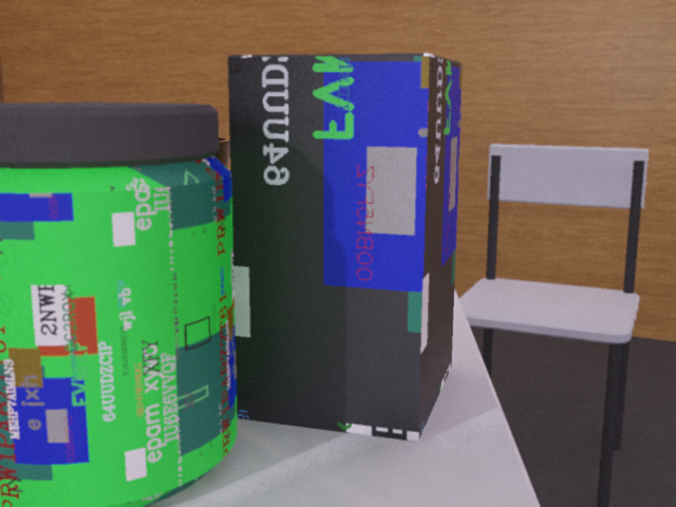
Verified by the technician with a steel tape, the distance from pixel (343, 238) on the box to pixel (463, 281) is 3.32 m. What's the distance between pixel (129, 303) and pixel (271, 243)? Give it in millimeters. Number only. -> 69
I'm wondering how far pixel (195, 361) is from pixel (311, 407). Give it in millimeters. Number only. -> 63
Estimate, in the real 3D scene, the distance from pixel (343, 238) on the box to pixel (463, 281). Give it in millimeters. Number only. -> 3320
